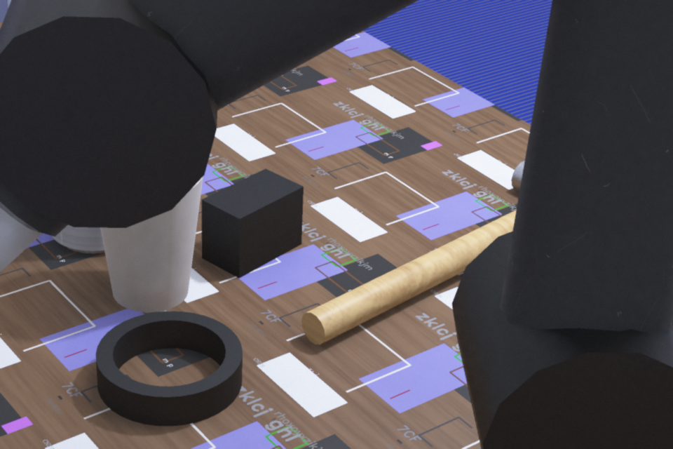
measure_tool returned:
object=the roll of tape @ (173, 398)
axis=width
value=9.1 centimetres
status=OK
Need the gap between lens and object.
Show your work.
Physical size ≈ 9.1 cm (as stated)
Edges: (97, 372), (242, 364)
Size in pixels = √((242 - 97)² + (372 - 364)²) = 145 px
Focal length ≈ 1410 px
Depth = focal length · physical size / size in pixels = 1410 · 9.1 / 145 = 88.5 cm
